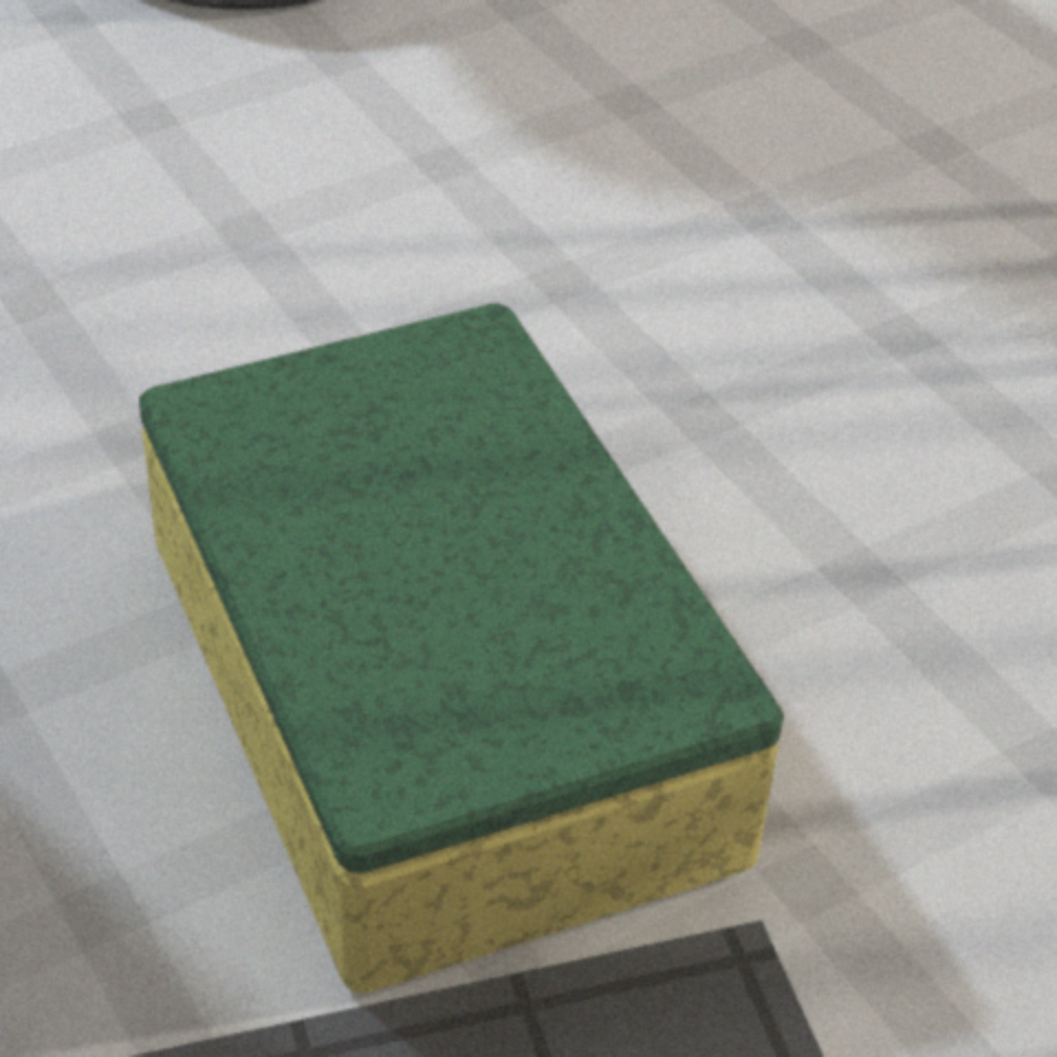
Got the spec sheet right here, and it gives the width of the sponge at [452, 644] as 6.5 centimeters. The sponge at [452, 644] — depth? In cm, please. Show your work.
Physical size = 6.5 cm, as given
Opposite edges: (233, 720), (664, 537)
Size in pixels = √((664 - 233)² + (720 - 537)²) = 468 px
Focal length ≈ 2130 px
Distance = focal length × physical size / size in pixels = 2130 × 6.5 / 468 = 29.6 cm
